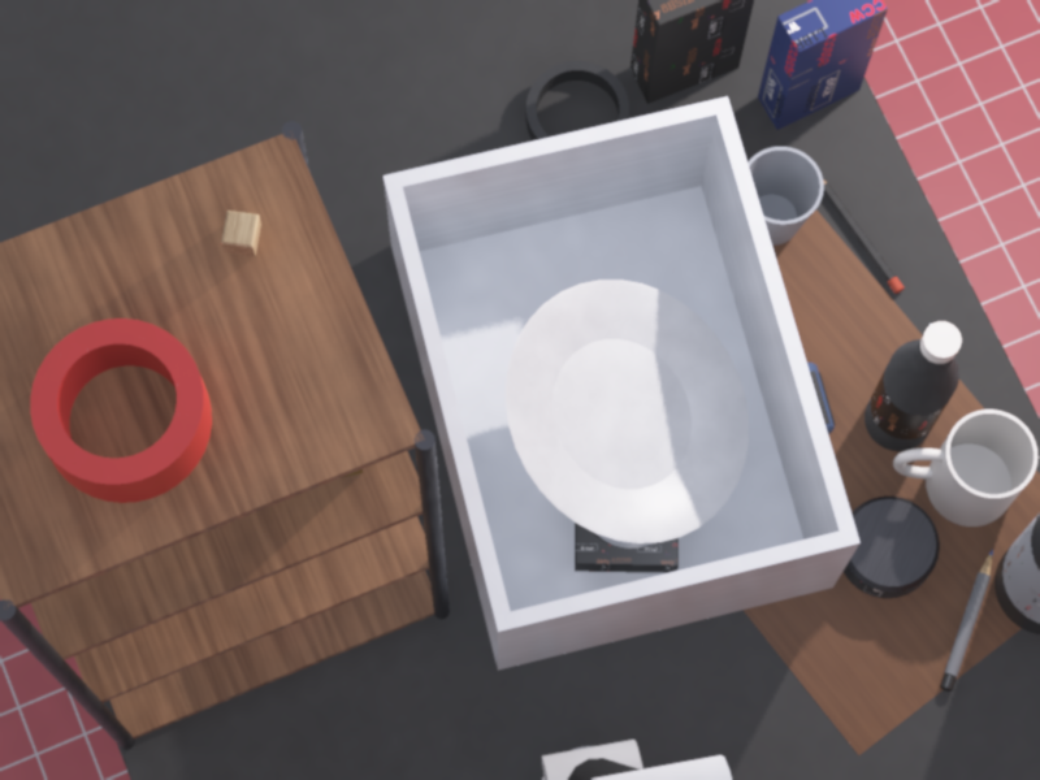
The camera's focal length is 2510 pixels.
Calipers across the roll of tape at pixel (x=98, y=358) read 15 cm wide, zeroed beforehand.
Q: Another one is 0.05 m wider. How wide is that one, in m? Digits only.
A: 0.2
